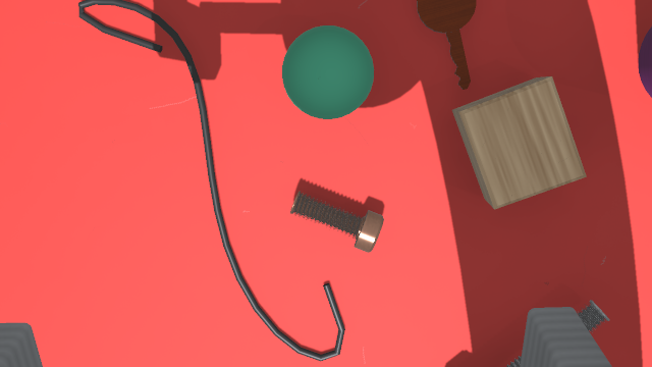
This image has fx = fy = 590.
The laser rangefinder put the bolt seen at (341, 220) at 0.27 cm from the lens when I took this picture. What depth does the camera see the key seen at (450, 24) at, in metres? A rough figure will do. About 0.26 m
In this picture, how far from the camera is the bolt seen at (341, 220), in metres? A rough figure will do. Roughly 0.27 m. The 0.27 cm figure must have the wrong number or unit.
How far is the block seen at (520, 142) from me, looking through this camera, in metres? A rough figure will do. About 0.24 m
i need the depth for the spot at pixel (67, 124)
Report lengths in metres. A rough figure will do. About 0.29 m
